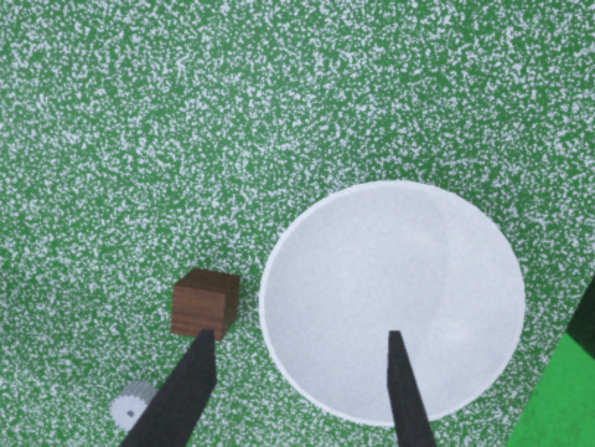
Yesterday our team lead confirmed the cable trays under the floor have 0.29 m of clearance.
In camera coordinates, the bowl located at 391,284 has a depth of 0.27 m.
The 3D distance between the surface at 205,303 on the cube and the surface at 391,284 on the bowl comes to 0.12 m.
